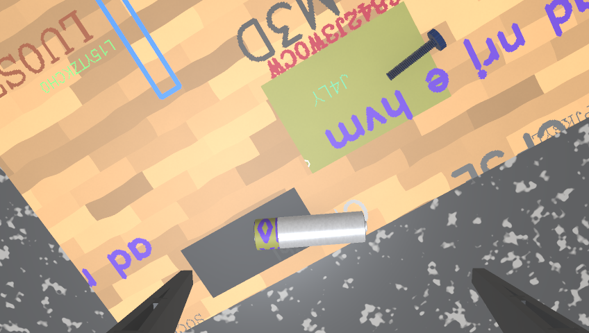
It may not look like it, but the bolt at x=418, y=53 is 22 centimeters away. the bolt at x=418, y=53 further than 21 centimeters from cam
Yes.
